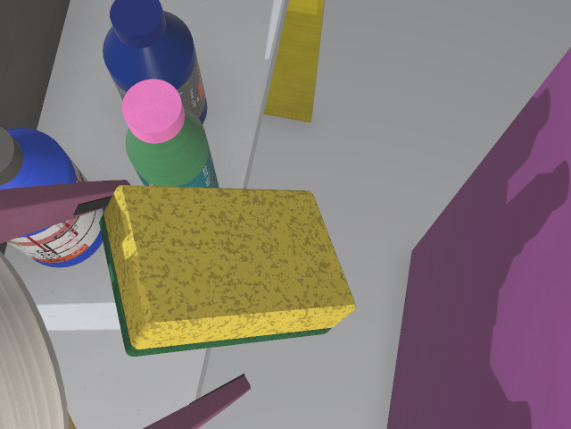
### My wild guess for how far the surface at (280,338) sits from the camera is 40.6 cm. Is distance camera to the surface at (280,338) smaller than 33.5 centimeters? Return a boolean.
true

